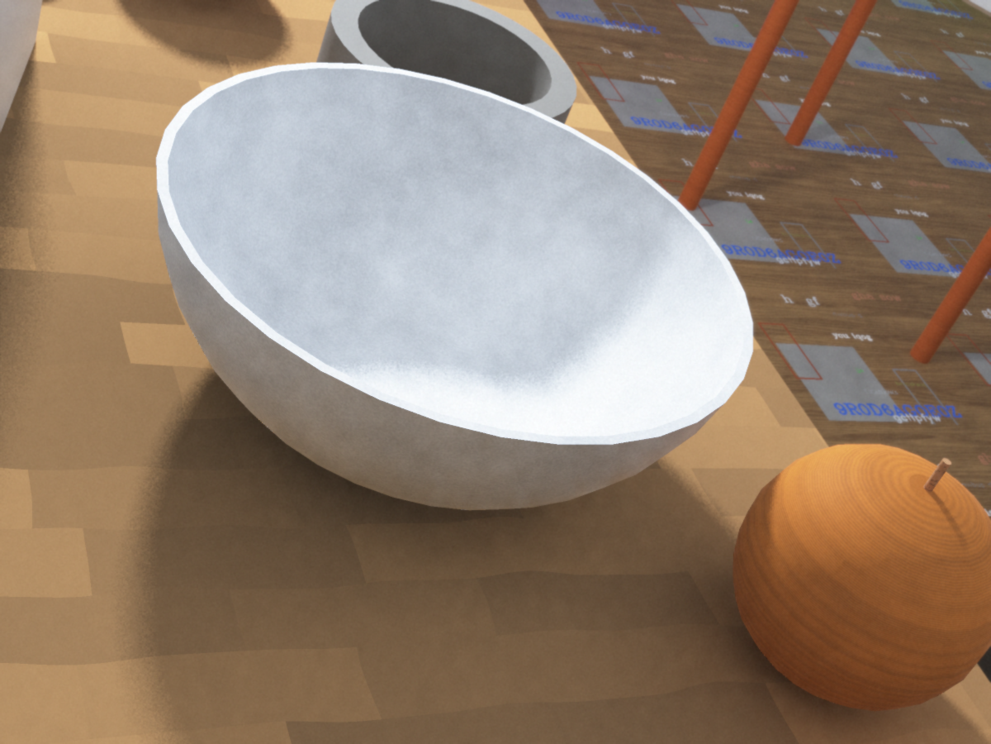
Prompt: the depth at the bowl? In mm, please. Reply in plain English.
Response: Its depth is about 496 mm.

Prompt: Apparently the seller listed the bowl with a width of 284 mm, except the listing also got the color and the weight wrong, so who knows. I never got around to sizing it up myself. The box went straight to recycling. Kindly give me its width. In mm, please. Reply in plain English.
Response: The bowl: about 161 mm.

